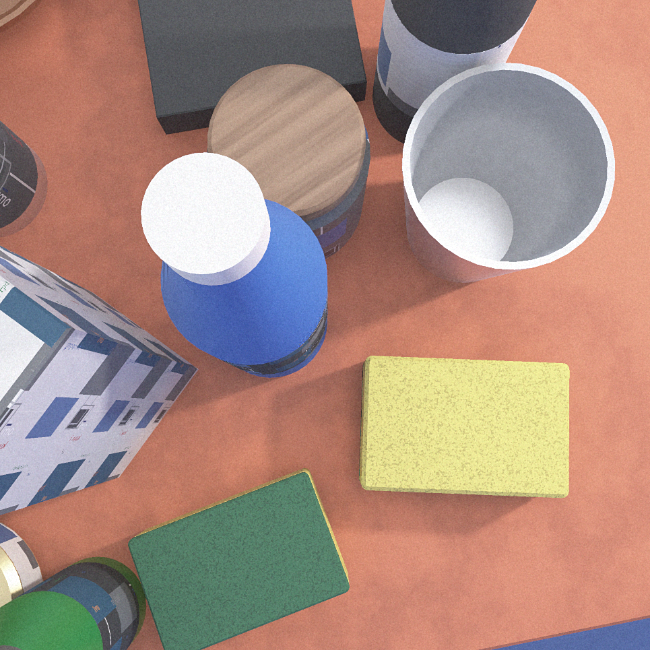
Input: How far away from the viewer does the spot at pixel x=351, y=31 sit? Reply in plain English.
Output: About 16.1 inches from the camera.
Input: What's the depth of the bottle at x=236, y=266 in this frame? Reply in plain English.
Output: Depth: 7.5 inches.
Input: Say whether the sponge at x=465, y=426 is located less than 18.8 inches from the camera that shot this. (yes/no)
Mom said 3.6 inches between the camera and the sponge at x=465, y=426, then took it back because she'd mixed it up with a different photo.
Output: Yes.
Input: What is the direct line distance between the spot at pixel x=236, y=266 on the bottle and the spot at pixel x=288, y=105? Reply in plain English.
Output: Around 6.2 inches.
